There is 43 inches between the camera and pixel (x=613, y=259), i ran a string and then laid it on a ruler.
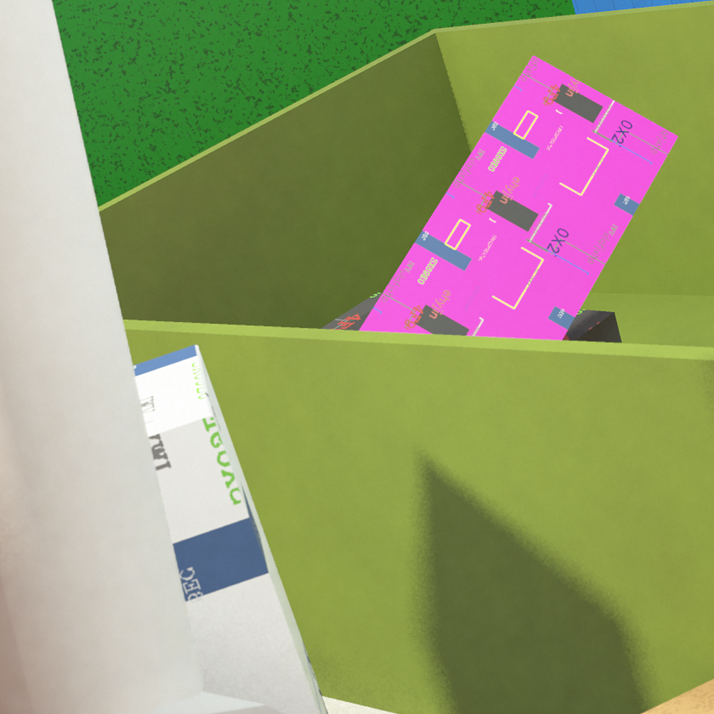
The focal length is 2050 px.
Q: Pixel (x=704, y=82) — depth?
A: 39 inches.
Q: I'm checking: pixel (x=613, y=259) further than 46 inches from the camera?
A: No.
